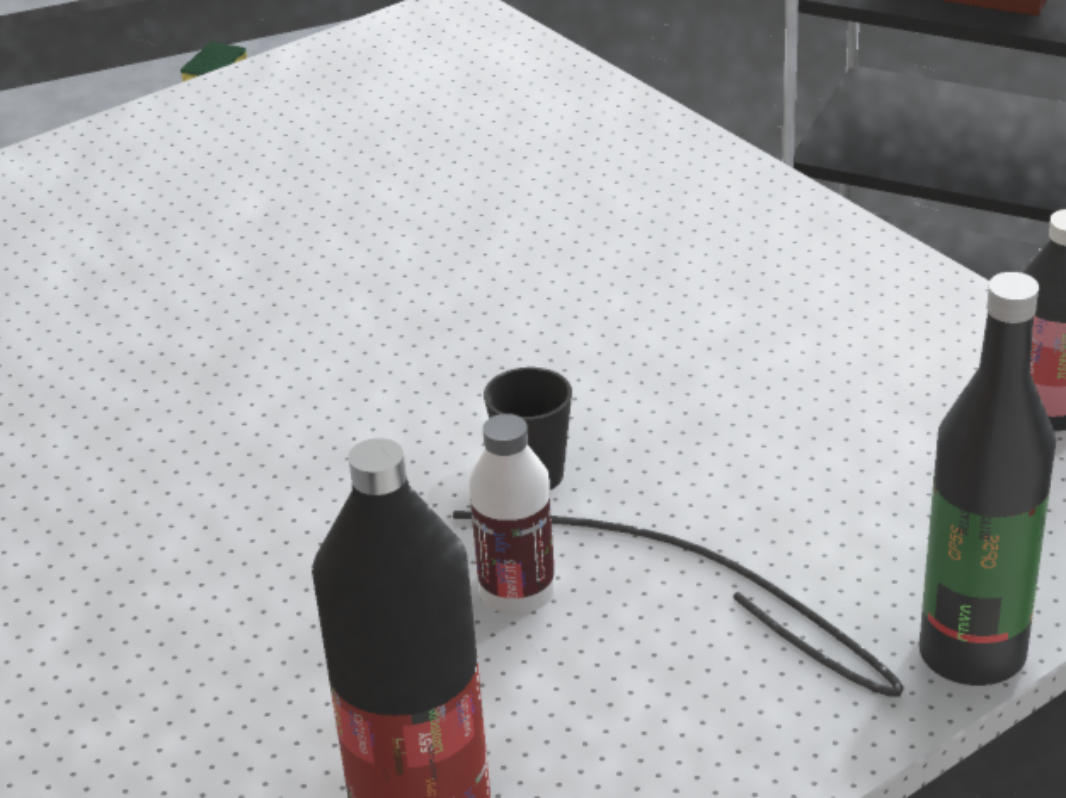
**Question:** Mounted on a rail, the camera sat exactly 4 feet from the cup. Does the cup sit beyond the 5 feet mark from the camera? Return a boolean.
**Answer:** False

